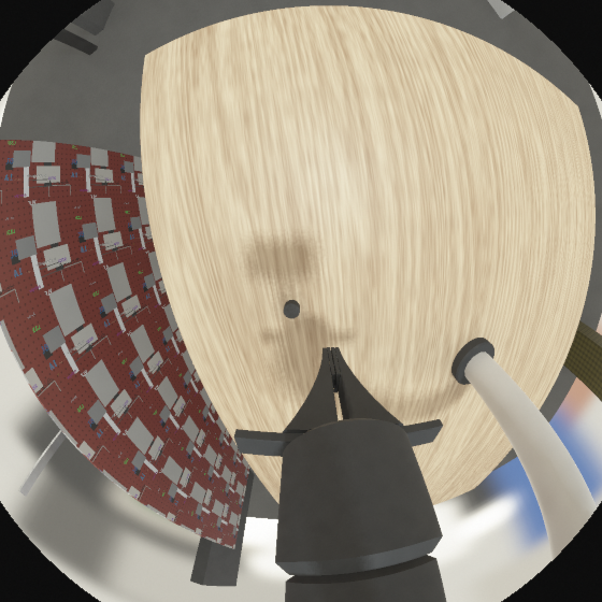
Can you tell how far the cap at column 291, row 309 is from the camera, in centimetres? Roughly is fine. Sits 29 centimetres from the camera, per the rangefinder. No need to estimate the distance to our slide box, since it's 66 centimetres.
29 centimetres
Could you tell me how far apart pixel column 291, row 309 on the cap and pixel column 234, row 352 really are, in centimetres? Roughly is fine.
12 centimetres
